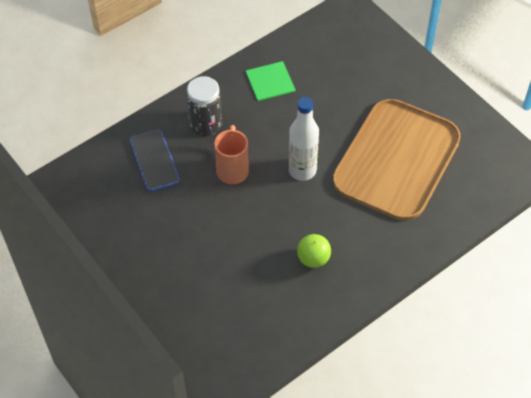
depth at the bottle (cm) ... 219
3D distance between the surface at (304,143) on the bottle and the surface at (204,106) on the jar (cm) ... 24
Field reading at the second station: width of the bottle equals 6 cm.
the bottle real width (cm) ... 6
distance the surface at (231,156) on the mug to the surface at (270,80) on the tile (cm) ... 32
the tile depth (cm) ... 254
